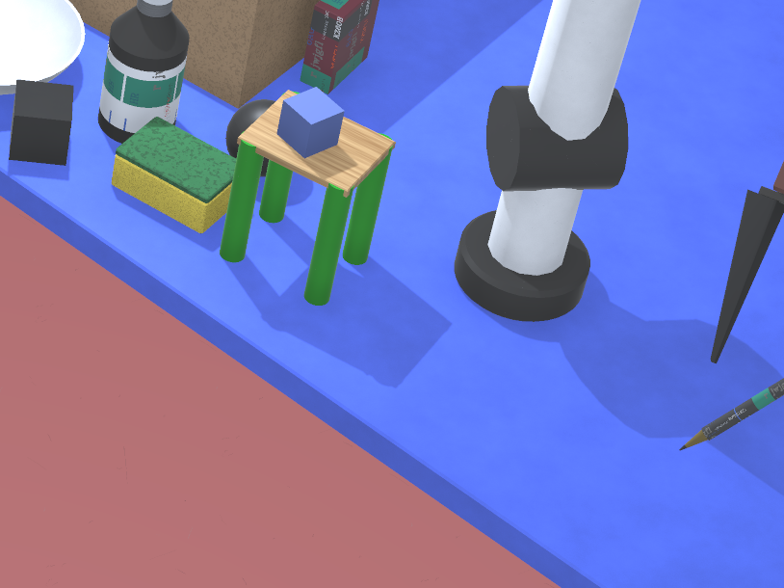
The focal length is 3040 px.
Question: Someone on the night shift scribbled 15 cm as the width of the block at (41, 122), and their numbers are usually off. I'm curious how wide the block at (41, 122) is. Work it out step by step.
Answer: Depth ≈ 258.2 cm
Edges: (11, 119), (70, 125)
Size in pixels = √((70 - 11)² + (125 - 119)²) = 59 px
Physical size = depth · size in pixels / focal length = 258.2 · 59 / 3040 = 5.0 cm
